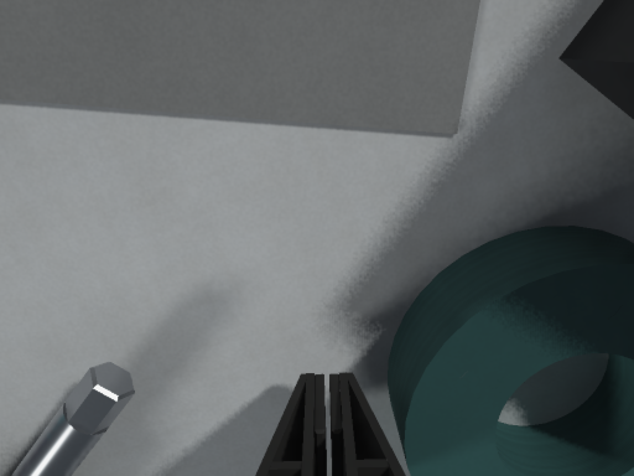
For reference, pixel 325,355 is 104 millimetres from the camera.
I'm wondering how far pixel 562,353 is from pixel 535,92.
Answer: 44 millimetres
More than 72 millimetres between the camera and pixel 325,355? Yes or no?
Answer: Yes
